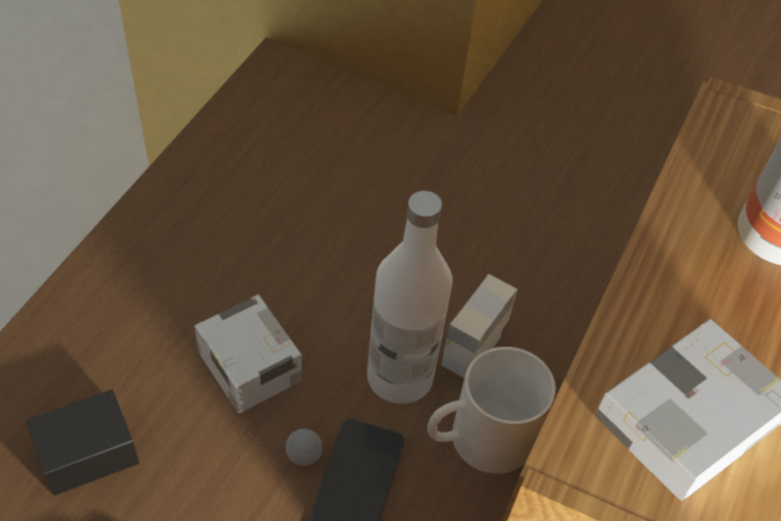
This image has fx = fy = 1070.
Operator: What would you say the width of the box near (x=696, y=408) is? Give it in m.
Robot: 0.095 m
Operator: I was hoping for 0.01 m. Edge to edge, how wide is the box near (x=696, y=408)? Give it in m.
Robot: 0.095 m
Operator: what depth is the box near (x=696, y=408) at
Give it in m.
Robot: 0.627 m
